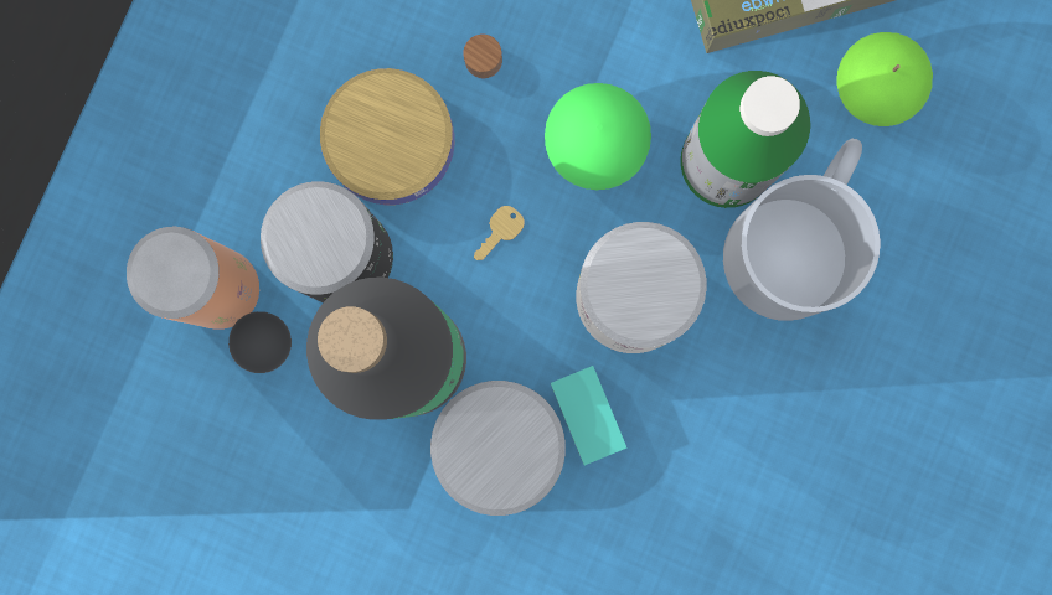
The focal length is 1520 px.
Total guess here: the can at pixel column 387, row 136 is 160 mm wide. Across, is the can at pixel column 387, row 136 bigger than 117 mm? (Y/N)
N
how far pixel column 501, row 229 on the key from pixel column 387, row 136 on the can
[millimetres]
approximately 97 mm
